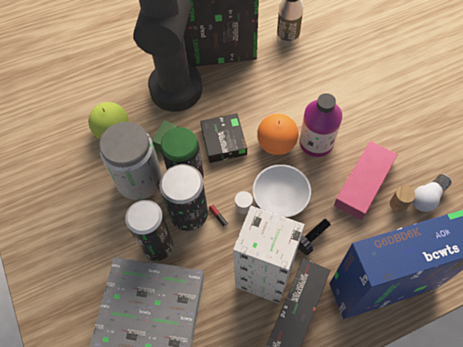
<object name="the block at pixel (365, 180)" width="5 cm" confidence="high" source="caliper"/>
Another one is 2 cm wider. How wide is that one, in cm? 7 cm
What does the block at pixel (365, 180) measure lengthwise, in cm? About 13.3 cm
